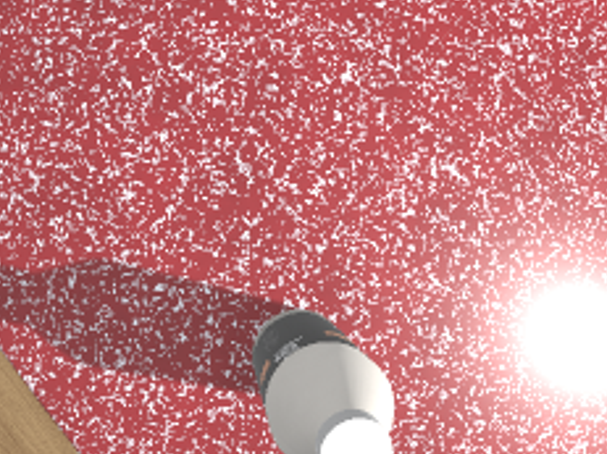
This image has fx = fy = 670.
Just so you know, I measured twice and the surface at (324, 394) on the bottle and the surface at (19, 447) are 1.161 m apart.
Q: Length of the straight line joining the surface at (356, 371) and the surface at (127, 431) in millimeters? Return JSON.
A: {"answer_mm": 256}
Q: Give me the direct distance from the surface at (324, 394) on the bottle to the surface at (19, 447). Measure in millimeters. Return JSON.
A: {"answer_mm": 1161}
